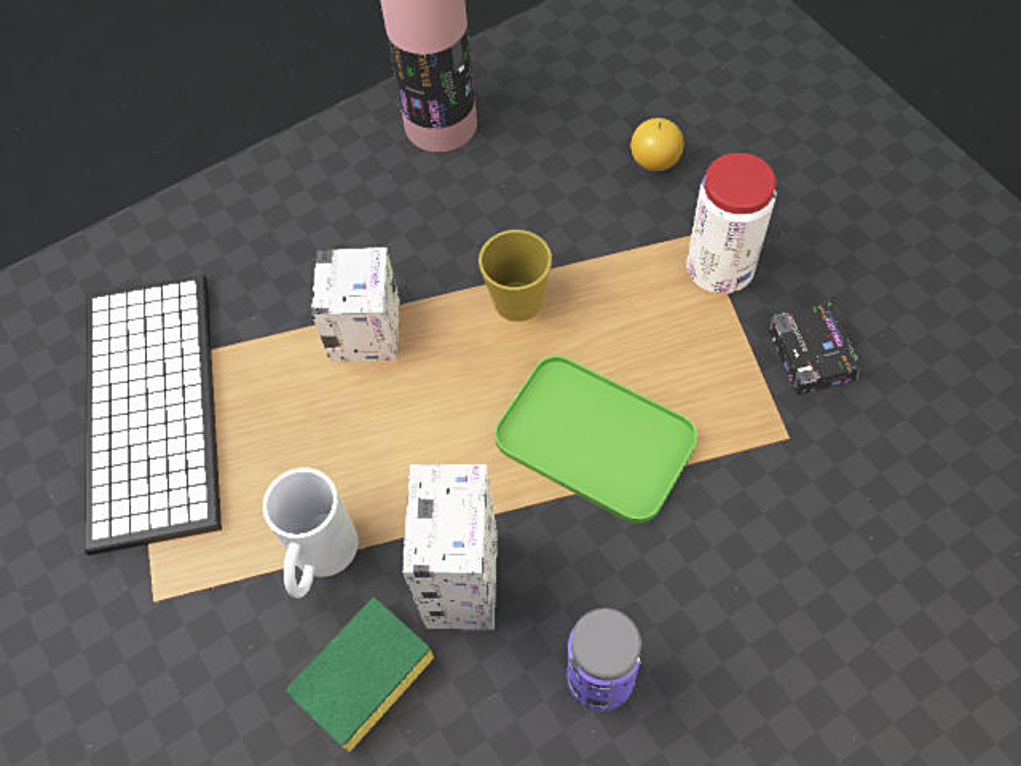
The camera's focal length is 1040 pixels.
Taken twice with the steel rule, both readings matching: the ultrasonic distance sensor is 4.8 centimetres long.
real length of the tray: 18.4 centimetres
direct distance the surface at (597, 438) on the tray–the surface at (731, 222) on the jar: 24.9 centimetres
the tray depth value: 104.9 centimetres
